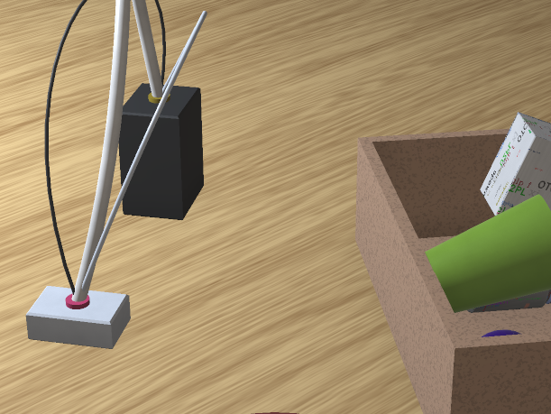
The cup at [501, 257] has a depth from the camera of 111.4 cm.
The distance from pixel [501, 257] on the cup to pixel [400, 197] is 29.5 cm.
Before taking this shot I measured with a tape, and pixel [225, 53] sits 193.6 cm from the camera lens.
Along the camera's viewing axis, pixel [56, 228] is 122.3 cm out.
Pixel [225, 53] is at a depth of 193.6 cm.
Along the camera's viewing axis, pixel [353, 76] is 185.4 cm out.
